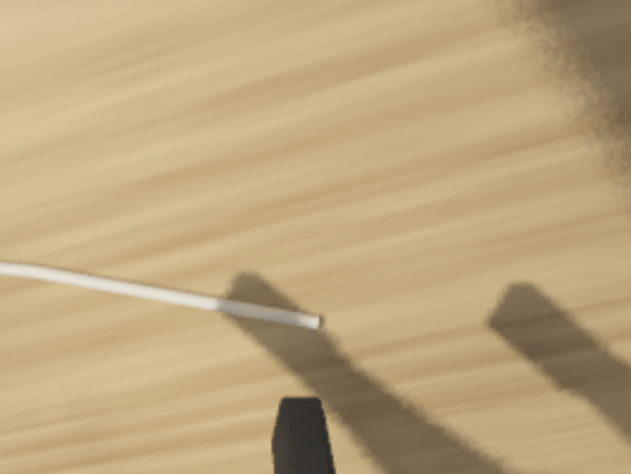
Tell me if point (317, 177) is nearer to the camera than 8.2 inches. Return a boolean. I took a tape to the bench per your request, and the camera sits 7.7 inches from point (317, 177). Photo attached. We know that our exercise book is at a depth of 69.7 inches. true
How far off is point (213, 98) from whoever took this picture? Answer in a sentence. That's 7.4 inches.
